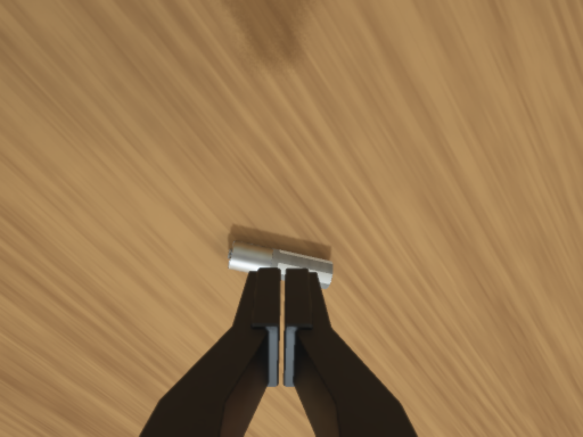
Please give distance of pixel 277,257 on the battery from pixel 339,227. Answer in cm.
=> 3.4 centimeters.
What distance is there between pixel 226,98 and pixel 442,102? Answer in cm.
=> 9.2 centimeters.
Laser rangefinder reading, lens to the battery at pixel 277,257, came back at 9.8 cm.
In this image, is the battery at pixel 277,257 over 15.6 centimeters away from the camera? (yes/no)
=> No.
